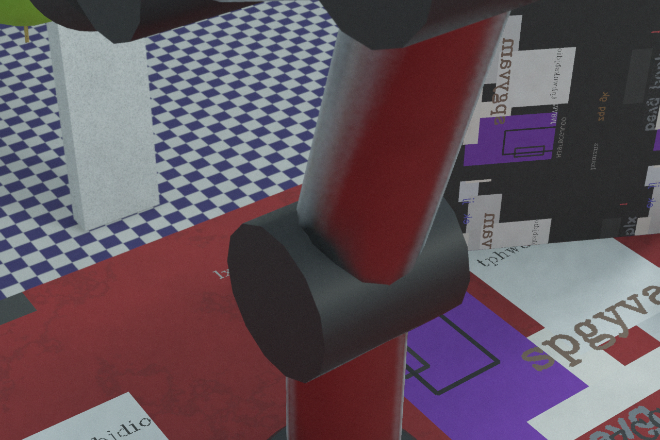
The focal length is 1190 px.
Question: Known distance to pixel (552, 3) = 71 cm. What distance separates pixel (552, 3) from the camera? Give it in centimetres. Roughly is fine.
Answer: 71 cm

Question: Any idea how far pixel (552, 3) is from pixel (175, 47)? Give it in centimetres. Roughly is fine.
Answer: 229 cm

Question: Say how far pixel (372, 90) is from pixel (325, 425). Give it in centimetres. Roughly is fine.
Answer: 19 cm

